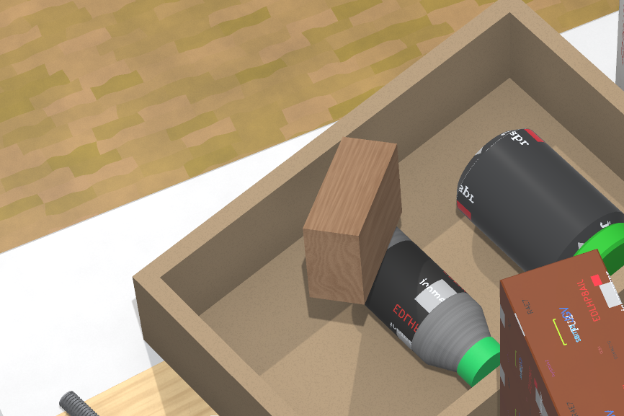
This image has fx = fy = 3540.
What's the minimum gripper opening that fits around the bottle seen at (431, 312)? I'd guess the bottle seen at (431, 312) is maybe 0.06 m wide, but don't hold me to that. Approx. 0.05 m.
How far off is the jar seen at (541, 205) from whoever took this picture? Approx. 2.1 m.
